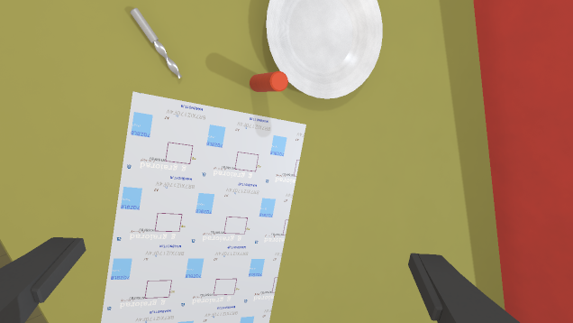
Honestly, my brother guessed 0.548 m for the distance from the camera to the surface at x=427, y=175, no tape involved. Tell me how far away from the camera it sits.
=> 0.575 m
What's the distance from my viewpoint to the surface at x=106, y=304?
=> 0.4 m
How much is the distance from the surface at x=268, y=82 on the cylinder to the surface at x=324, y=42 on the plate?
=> 0.128 m
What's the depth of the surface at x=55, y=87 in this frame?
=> 0.346 m
